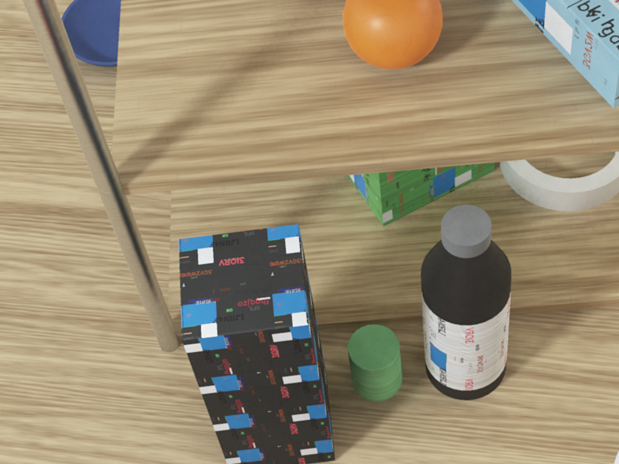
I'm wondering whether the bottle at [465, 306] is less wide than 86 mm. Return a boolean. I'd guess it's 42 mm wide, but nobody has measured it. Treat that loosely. true
